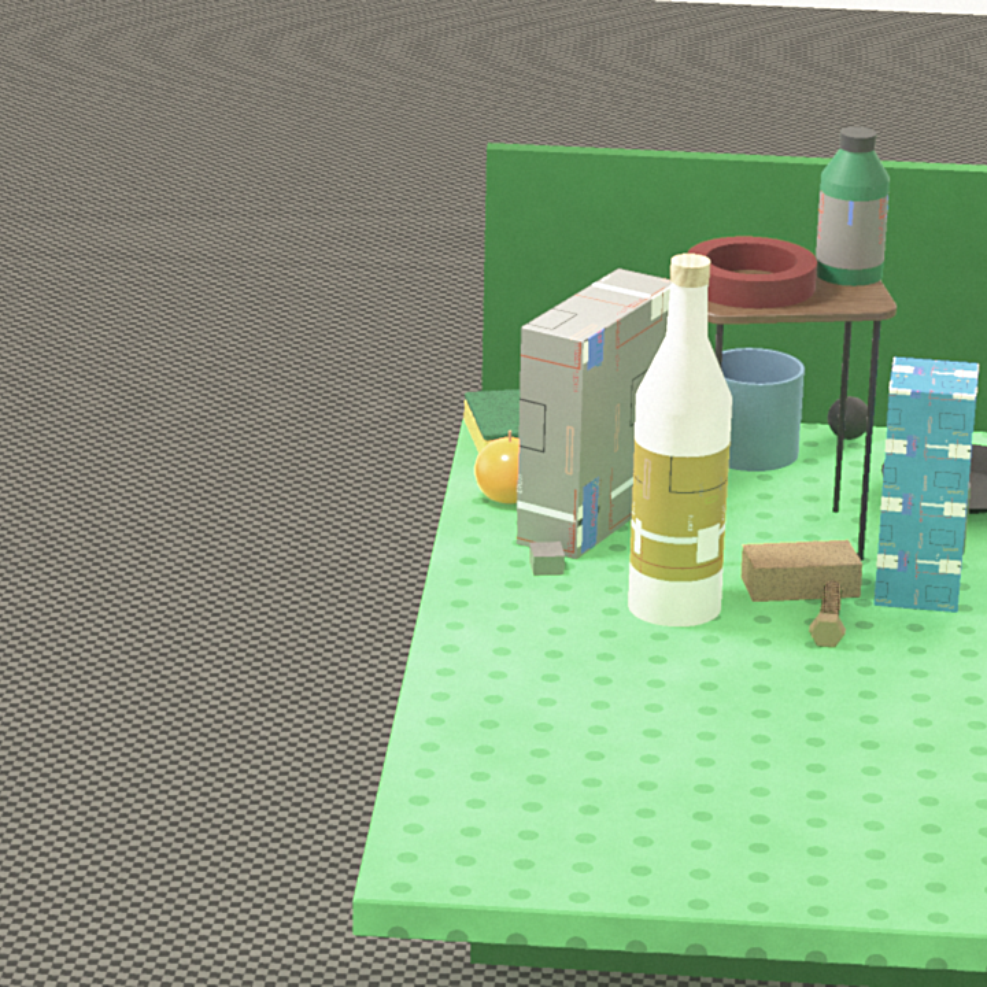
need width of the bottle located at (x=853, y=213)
approx. 0.05 m
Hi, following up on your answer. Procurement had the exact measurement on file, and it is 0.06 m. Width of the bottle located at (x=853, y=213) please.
0.06 m
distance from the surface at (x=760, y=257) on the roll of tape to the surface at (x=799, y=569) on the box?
approx. 0.3 m
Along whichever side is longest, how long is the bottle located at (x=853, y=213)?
approx. 0.15 m
